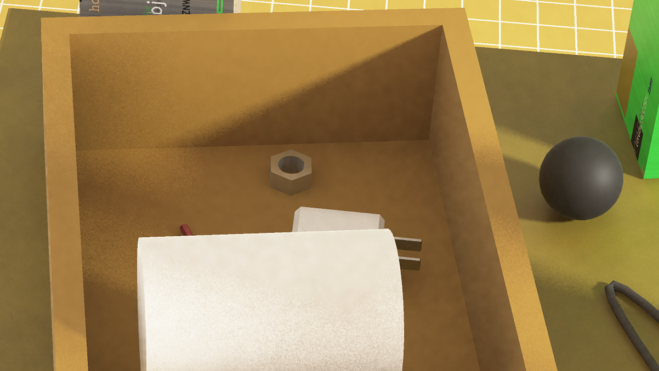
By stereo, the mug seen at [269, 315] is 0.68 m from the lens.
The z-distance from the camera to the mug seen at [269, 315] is 0.68 m.
